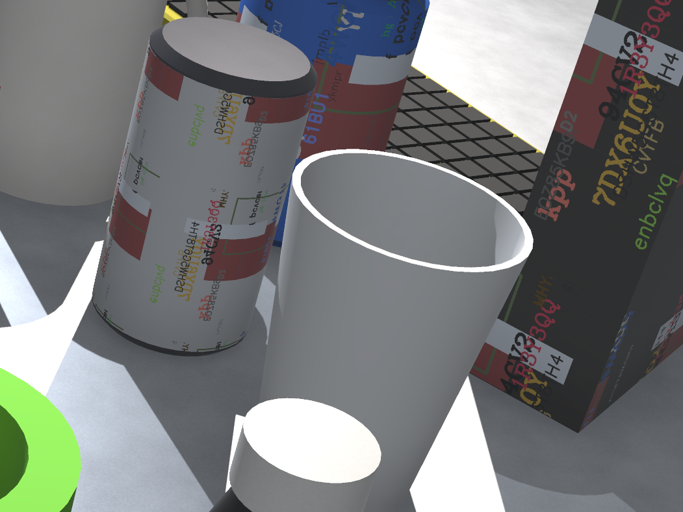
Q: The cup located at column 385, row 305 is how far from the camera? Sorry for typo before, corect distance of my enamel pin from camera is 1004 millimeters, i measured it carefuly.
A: Close to 536 millimeters.
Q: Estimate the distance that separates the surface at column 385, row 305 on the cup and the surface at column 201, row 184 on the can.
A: Around 113 millimeters, point to point.
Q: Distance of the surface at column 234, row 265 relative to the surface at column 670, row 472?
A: My estimate is 201 millimeters.
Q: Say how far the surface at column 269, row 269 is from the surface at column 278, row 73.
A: Around 147 millimeters, point to point.
